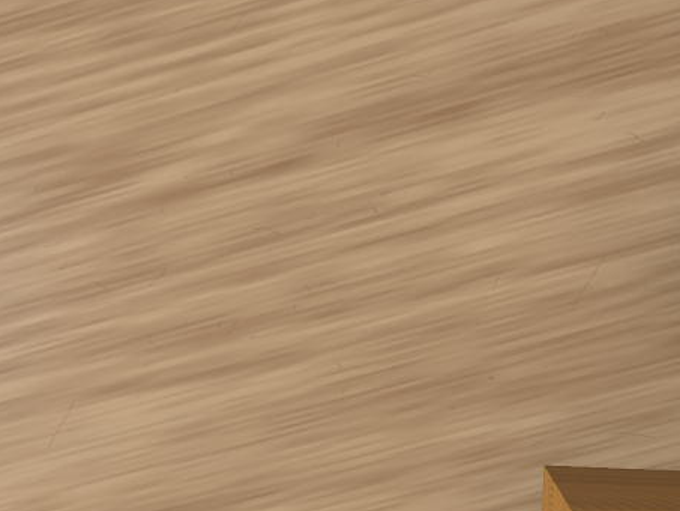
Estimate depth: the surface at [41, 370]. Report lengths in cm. 22.1
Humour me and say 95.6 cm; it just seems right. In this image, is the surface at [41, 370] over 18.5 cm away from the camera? Yep.
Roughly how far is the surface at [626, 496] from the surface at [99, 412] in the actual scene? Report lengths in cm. 15.7
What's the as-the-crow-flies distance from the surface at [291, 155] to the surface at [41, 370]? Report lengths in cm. 10.2
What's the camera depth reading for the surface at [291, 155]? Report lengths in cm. 21.2
